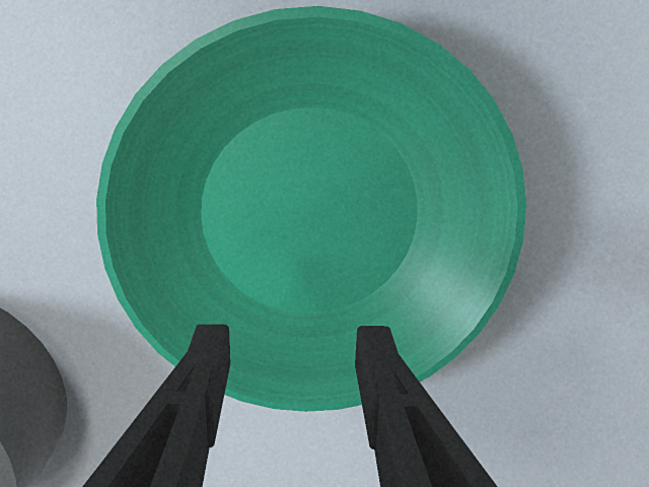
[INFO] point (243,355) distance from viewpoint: 8.5in
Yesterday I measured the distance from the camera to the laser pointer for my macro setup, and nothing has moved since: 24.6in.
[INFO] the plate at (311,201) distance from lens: 8.1in
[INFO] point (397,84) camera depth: 7.2in
